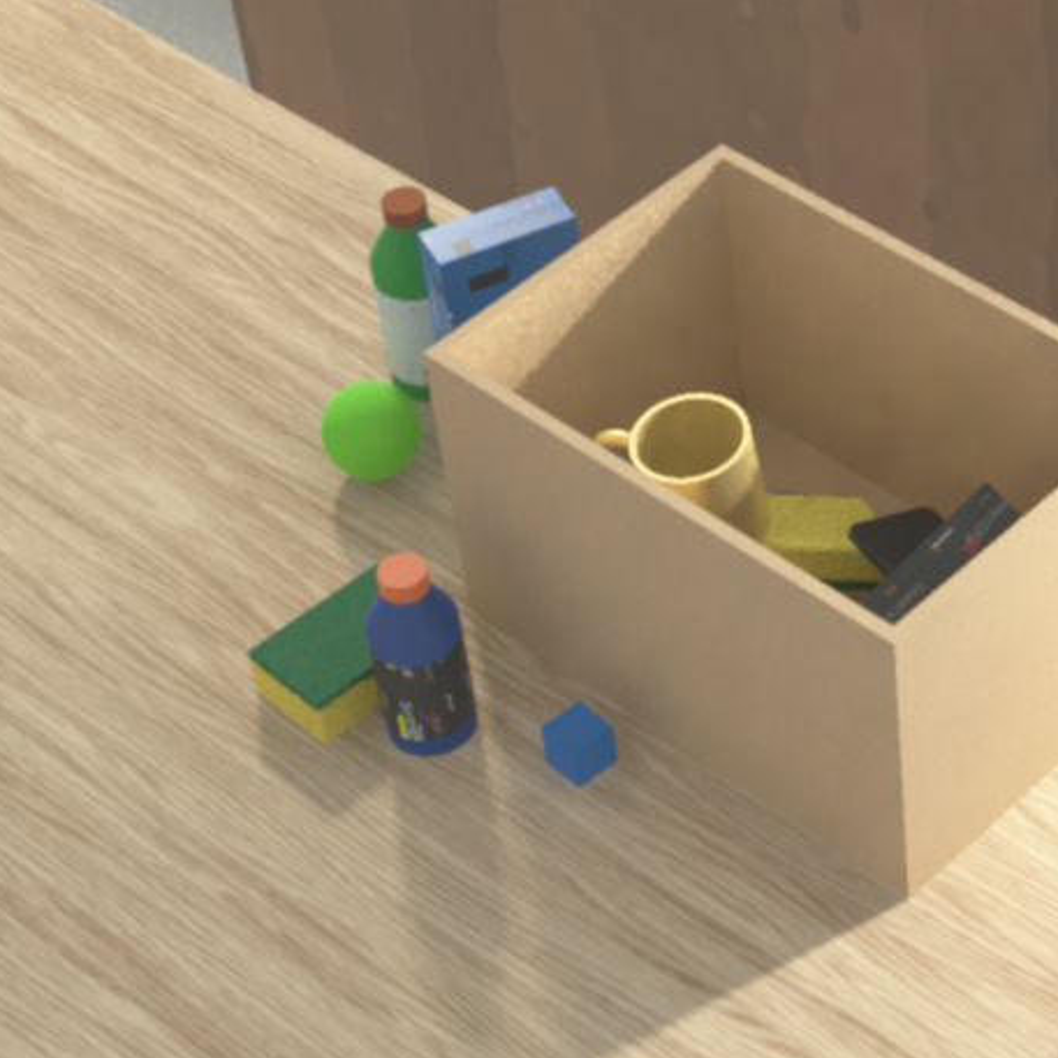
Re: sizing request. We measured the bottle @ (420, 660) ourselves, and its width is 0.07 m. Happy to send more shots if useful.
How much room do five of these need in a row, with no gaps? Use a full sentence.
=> That would be 0.35 m.
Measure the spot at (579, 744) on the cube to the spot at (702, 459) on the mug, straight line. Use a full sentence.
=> From the spot at (579, 744) on the cube to the spot at (702, 459) on the mug it is 0.24 m.
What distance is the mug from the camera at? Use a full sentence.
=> Measured from the camera, the mug is 2.59 m away.
